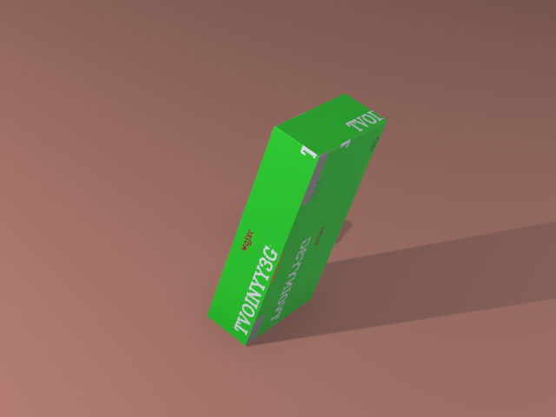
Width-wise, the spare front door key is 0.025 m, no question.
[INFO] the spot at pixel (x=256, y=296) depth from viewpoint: 0.763 m
